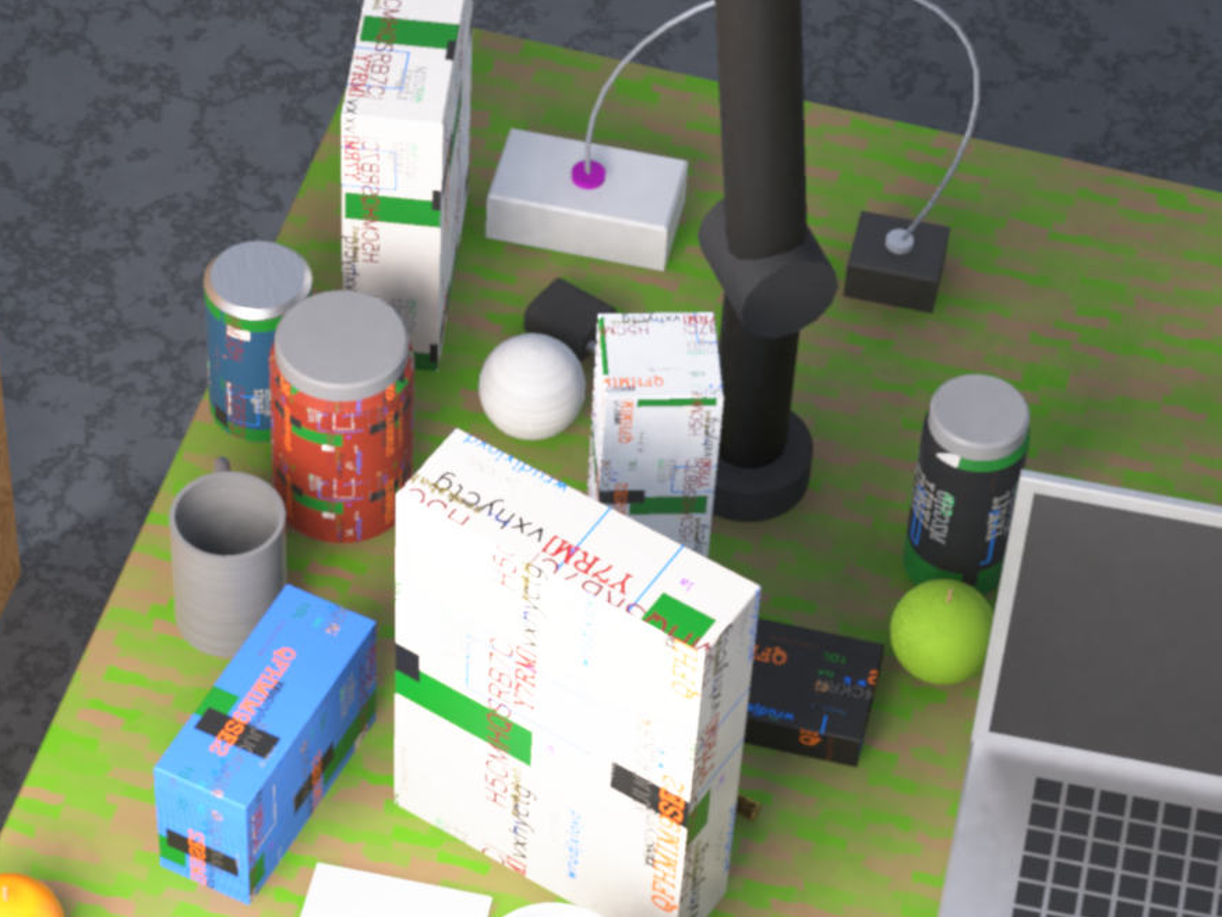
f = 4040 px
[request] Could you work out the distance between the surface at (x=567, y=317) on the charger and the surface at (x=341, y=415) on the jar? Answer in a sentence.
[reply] In the real scene, the surface at (x=567, y=317) on the charger and the surface at (x=341, y=415) on the jar are separated by 0.25 metres, point to point.
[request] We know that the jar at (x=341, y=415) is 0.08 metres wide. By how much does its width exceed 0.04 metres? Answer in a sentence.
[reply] Going by the figure you gave, it's 0.04 metres.
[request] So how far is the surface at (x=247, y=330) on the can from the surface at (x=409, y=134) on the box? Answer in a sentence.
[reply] Taking depth into account, the surface at (x=247, y=330) on the can and the surface at (x=409, y=134) on the box are 0.15 metres apart.
